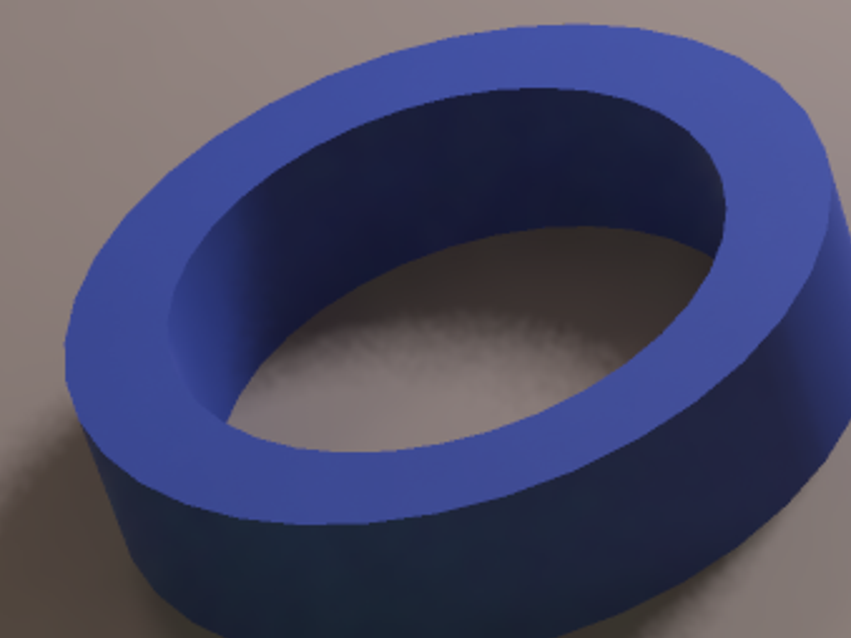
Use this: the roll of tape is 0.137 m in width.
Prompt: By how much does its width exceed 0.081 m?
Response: That comes to 0.056 m.

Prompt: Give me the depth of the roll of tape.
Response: 1.28 m from the camera.

